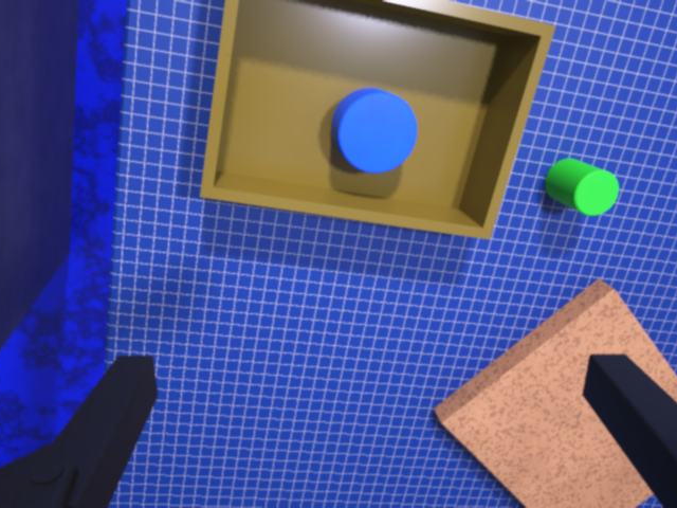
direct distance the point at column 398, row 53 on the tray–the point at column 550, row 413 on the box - 303 millimetres.
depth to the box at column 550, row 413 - 470 millimetres.
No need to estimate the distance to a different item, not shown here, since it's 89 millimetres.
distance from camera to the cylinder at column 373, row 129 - 352 millimetres.
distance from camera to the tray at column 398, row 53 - 366 millimetres.
